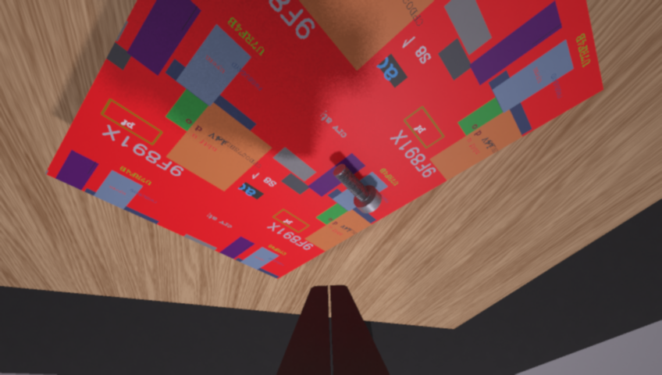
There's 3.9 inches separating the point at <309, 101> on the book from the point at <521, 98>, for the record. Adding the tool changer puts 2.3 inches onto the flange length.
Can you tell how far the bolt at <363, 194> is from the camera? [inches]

5.8

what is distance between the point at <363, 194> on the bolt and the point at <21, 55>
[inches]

7.4

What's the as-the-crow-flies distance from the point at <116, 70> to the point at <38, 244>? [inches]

9

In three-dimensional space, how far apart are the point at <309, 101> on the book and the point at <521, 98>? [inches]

3.9

